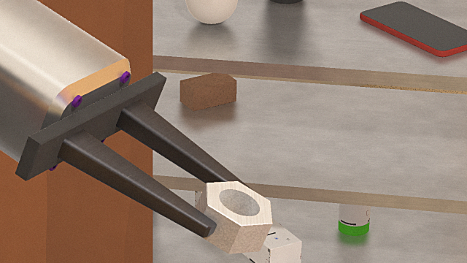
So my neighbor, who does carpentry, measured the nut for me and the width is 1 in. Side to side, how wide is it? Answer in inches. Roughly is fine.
1 in
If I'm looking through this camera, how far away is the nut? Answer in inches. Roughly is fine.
24 in
